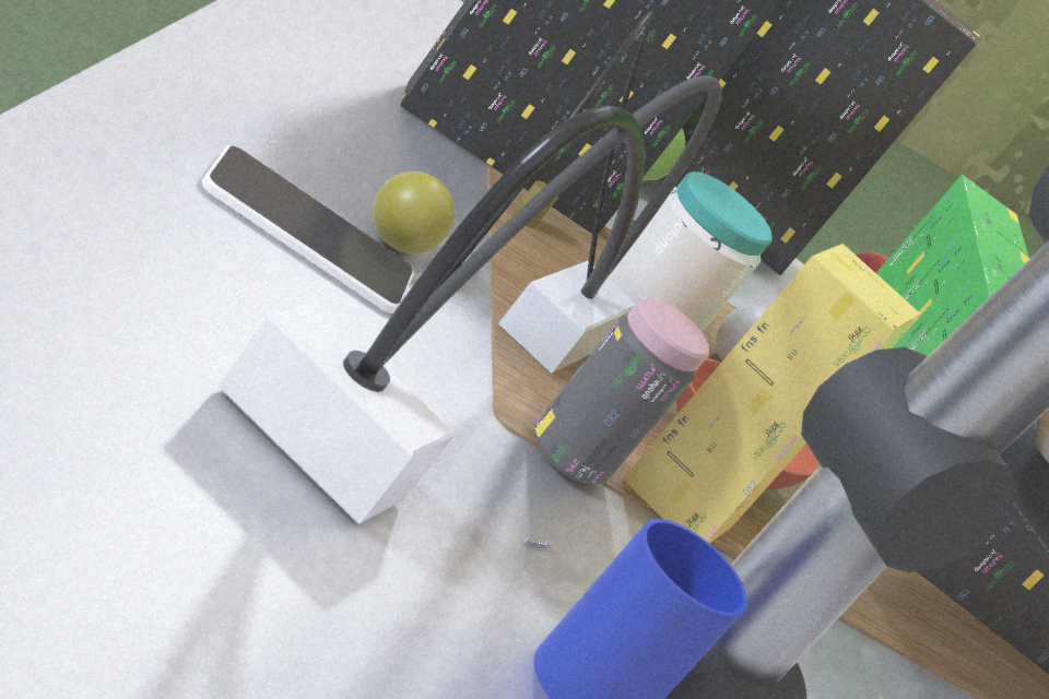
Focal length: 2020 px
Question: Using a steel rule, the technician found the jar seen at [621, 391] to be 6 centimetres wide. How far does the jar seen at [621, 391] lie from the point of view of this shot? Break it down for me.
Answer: Physical size = 6.0 cm (given)
Endpoints: (585, 362), (657, 421)
Size in pixels = √((657 - 585)² + (421 - 362)²) = 93 px
Distance from the camera = focal length × physical size / size in pixels = 2020 × 6.0 / 93 = 130.3 cm
